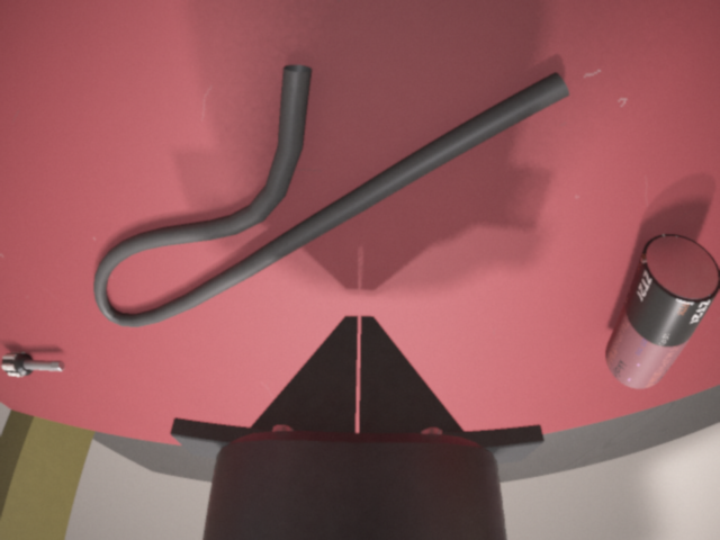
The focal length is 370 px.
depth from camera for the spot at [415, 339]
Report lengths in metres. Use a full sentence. Seen from the camera, the spot at [415, 339] lies at a depth of 0.154 metres.
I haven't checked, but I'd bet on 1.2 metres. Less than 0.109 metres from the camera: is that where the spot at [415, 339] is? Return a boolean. false
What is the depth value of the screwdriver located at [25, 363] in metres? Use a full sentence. The camera sees the screwdriver located at [25, 363] at a depth of 0.199 metres.
